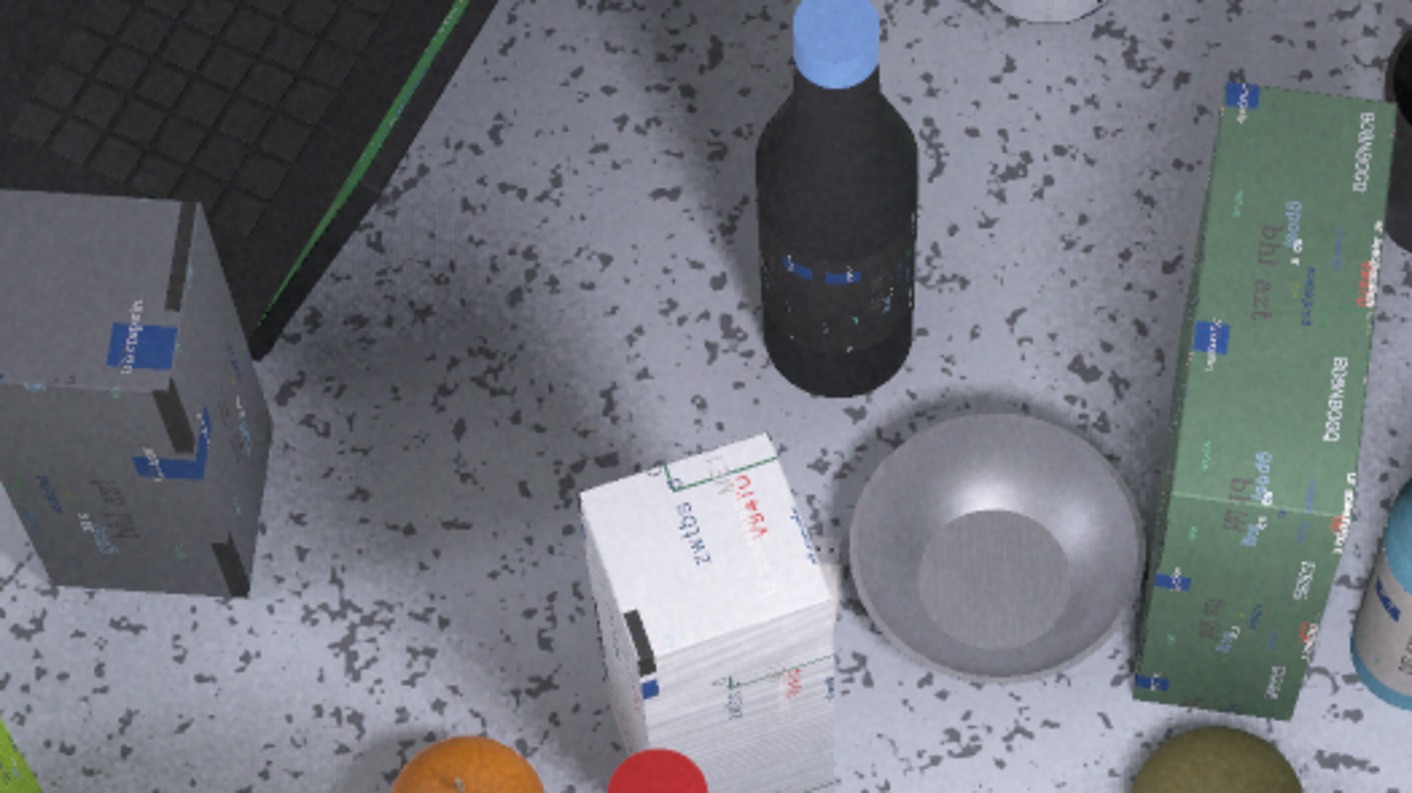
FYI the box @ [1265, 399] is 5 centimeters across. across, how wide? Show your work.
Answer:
Actual size ≈ 5.0 cm (from the question)
So the width is 5.0 cm.
